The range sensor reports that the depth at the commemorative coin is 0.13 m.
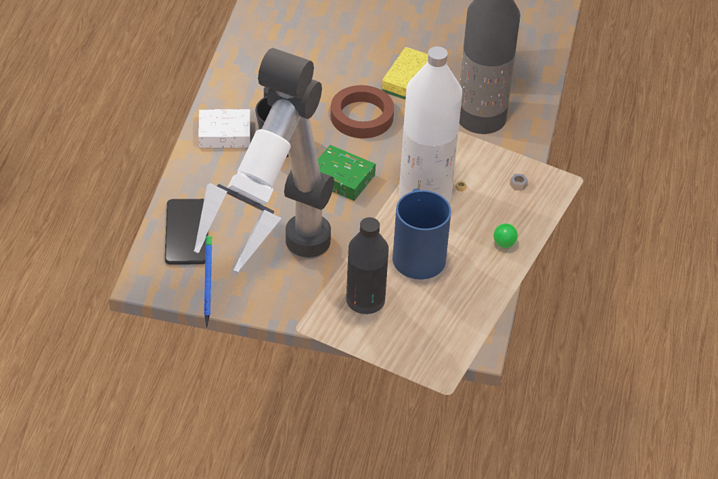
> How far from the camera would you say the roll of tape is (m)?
about 3 m
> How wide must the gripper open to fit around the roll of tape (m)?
about 0.1 m
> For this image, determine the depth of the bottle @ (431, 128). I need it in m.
about 2.7 m
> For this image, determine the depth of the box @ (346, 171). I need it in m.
about 2.9 m
